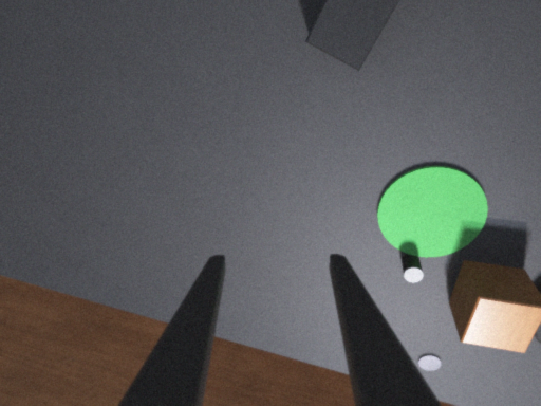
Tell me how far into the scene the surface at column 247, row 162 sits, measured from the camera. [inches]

14 in

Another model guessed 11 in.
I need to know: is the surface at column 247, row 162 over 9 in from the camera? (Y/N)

Y

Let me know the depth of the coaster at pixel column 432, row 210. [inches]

13 in

